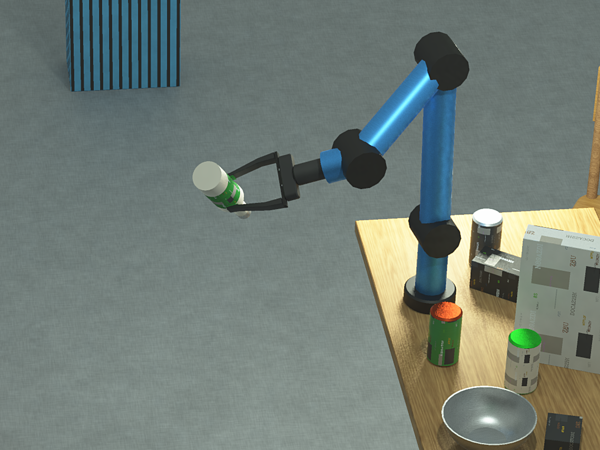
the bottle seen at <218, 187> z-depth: 488 centimetres
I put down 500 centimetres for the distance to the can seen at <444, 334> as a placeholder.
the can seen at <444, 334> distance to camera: 505 centimetres
